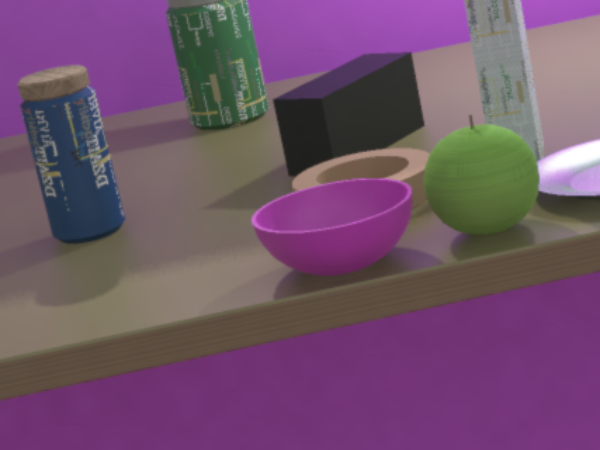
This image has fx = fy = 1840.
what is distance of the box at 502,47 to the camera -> 1.42 m
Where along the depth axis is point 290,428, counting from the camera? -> 2.12 m
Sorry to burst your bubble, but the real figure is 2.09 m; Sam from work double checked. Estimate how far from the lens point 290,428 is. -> 2.09 m
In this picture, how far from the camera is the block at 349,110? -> 1.55 m
